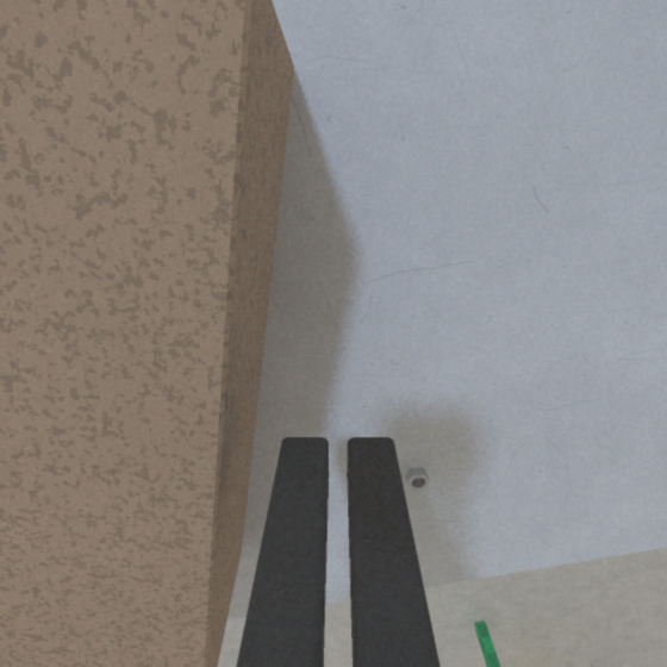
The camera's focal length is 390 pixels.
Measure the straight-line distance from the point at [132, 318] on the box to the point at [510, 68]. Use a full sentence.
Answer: From the point at [132, 318] on the box to the point at [510, 68] it is 13.1 cm.
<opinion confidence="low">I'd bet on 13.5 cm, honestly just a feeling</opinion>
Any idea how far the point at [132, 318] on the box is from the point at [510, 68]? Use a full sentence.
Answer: Measured point to point, the point at [132, 318] on the box and the point at [510, 68] are 13.1 cm apart.
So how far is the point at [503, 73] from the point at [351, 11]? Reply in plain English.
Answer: Straight-line distance, the point at [503, 73] to the point at [351, 11]: 5 cm.
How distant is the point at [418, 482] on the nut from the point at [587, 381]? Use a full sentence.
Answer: Taking depth into account, the point at [418, 482] on the nut and the point at [587, 381] are 8.9 cm apart.
